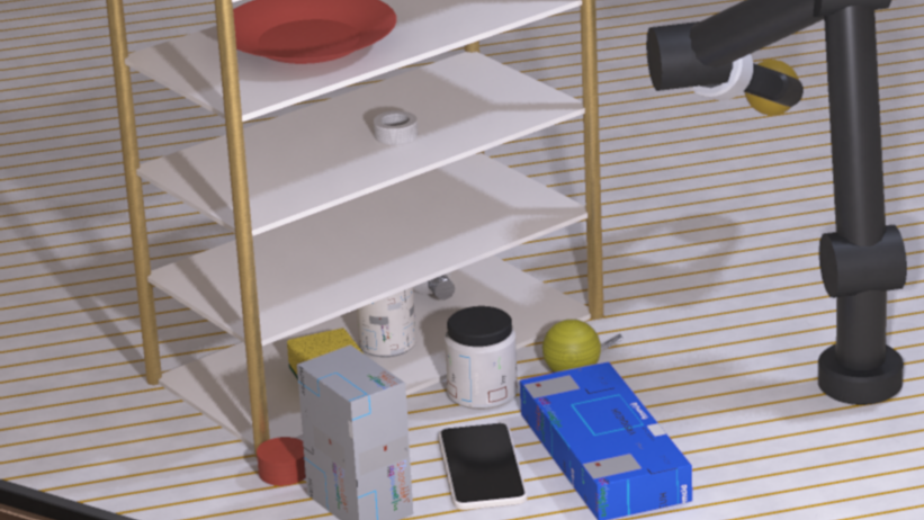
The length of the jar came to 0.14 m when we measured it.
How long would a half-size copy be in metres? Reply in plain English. It works out to 0.07 m.
